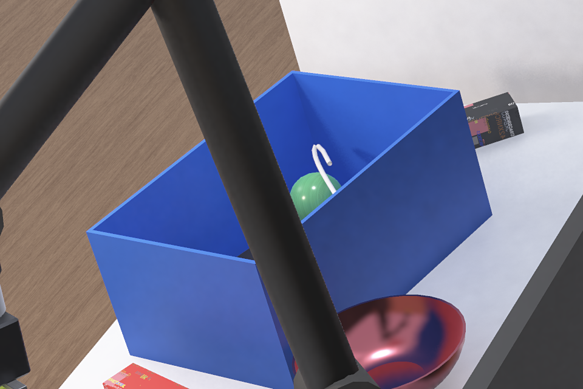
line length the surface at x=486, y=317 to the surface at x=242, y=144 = 0.52 metres
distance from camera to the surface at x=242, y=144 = 2.25 metres
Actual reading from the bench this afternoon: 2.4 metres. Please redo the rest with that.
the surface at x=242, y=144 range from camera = 2.4 metres
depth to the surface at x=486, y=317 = 2.84 metres
